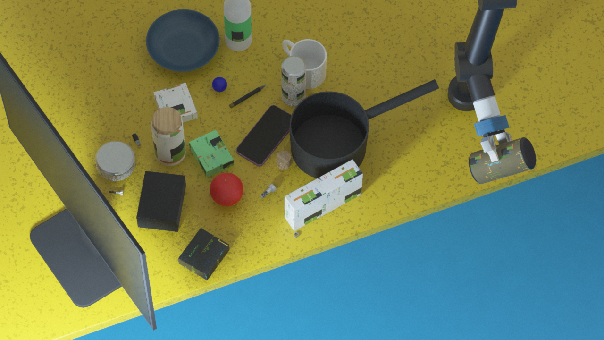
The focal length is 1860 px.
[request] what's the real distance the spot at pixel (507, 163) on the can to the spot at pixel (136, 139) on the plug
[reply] 2.8 ft
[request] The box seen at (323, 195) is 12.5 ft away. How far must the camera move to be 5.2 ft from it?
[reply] 7.3 ft
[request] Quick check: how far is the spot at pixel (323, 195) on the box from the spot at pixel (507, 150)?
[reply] 1.4 ft
